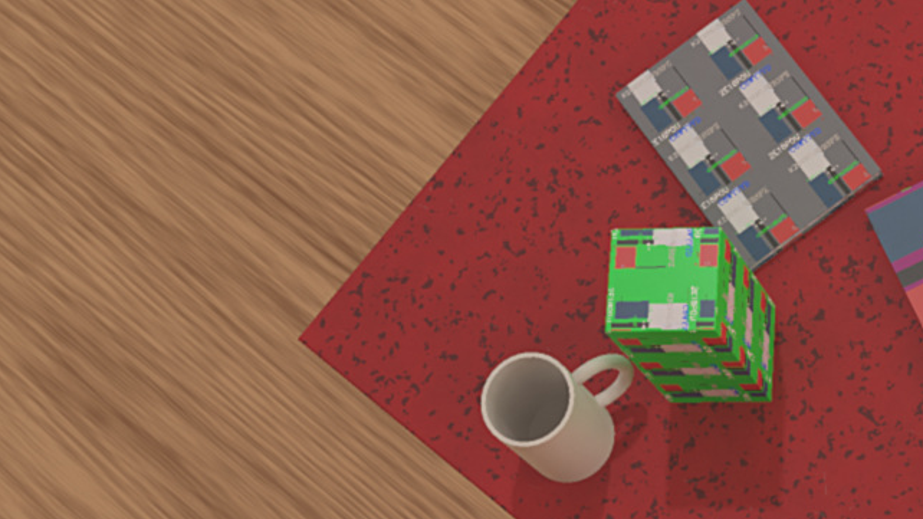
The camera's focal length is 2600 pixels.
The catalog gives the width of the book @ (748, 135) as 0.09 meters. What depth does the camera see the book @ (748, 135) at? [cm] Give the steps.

Real span ≈ 9.0 cm (your figure)
Edges: (683, 183), (813, 86)
Span in the image = √((813 − 683)² + (183 − 86)²) = 162 px
Depth = focal length × real span / span in the image = 2600 × 9.0 / 162 = 144.4 cm
